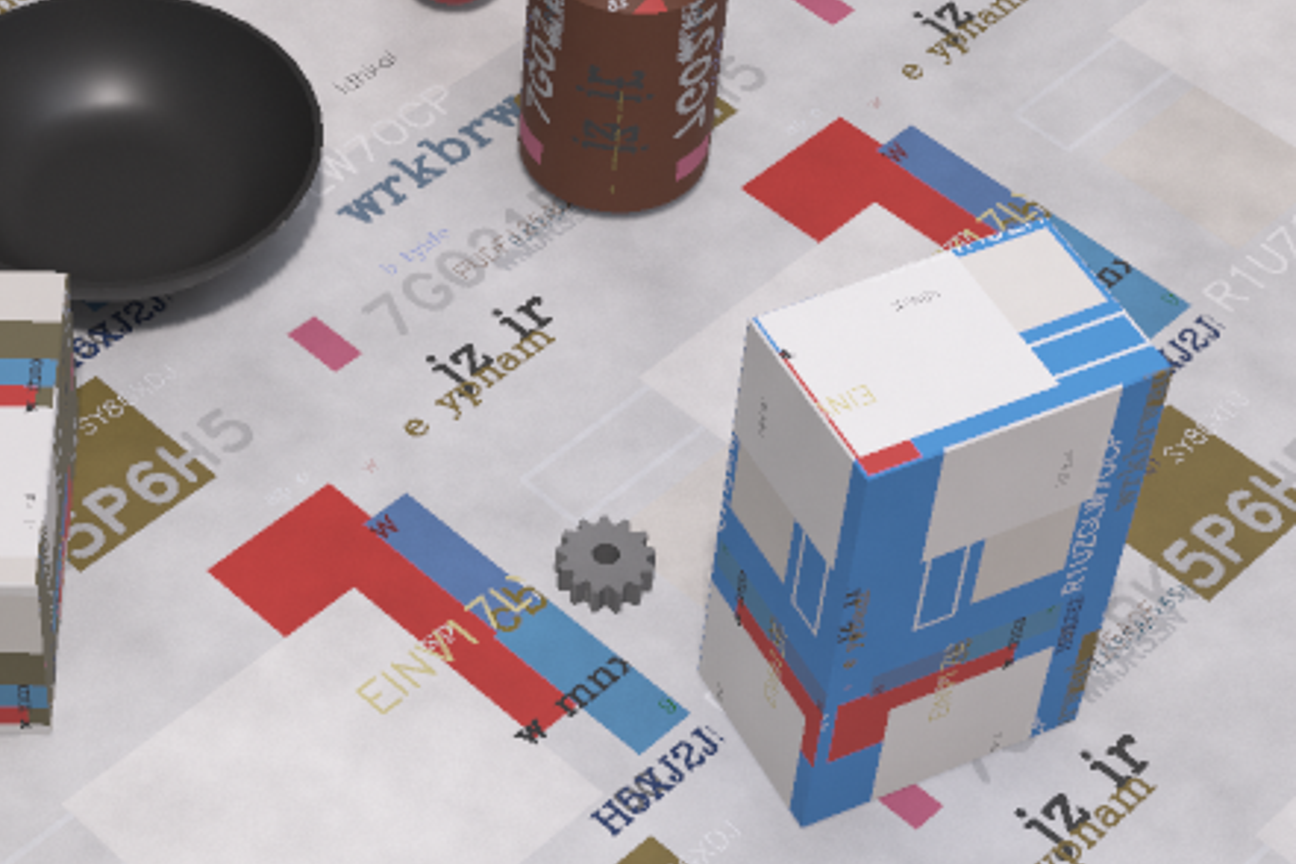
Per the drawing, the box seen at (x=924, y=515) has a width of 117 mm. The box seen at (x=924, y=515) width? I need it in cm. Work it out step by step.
Actual span ≈ 11.7 cm, as given
There's nothing to calculate: the width is 11.7 cm.
